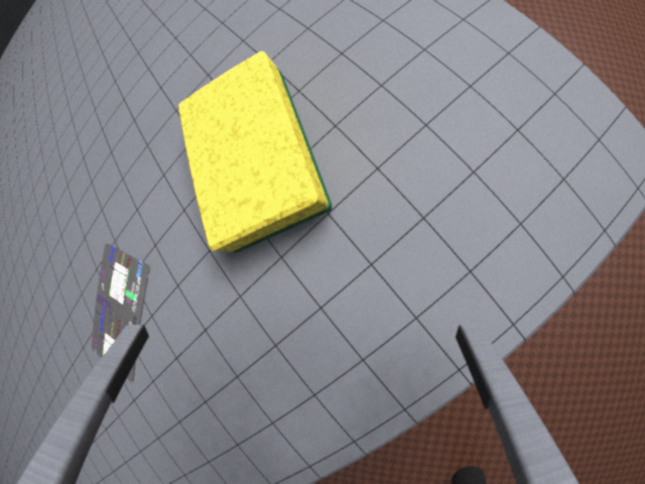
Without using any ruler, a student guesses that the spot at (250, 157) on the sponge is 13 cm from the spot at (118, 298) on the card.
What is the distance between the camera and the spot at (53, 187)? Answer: I'd say 24.6 cm.
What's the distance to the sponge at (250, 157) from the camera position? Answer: Approximately 14.5 cm.
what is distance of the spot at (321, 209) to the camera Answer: Depth: 14.8 cm.
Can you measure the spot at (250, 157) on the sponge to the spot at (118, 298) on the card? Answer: Roughly 14.4 cm.
